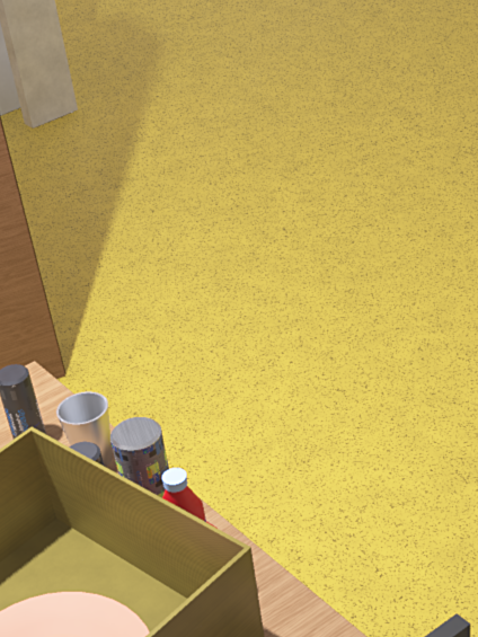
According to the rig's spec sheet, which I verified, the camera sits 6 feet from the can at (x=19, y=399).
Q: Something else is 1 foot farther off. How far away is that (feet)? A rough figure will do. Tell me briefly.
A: Going by the figure you gave, it's 7 feet.
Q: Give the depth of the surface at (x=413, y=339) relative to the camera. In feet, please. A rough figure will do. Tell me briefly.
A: The camera is 10 feet from the surface at (x=413, y=339).
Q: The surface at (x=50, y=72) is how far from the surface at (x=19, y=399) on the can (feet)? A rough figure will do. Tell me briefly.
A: 10 feet
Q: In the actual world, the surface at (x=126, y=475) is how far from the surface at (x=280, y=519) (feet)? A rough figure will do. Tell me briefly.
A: 3 feet
